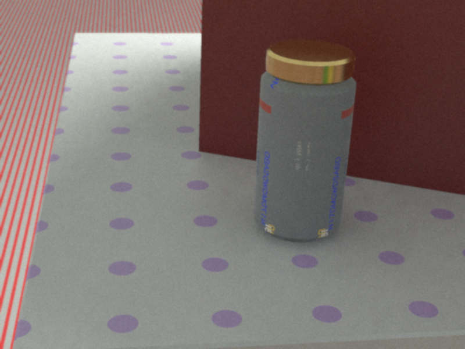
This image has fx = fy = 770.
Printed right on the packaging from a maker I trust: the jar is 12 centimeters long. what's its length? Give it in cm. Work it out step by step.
Actual size ~ 12.0 cm (your figure)
There's nothing to calculate: the length is 12.0 cm.
